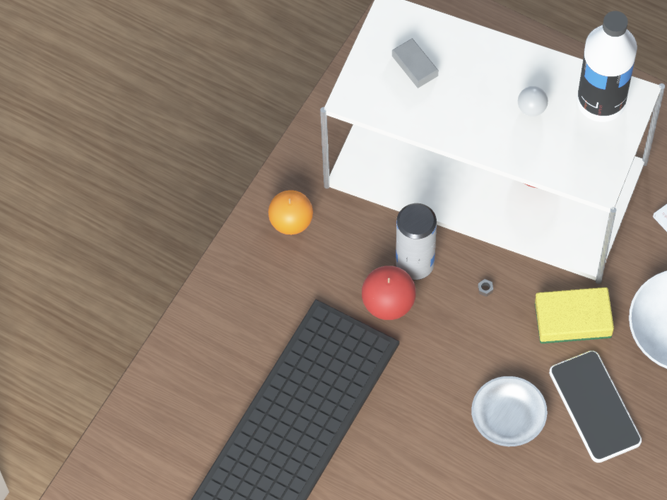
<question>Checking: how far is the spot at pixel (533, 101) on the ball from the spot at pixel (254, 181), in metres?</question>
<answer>0.45 metres</answer>
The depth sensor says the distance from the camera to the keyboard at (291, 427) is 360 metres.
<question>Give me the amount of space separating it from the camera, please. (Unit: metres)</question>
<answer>Roughly 2.93 metres. The 360 metres figure must have the wrong number or unit.</answer>
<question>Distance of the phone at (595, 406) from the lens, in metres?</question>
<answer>2.95 metres</answer>
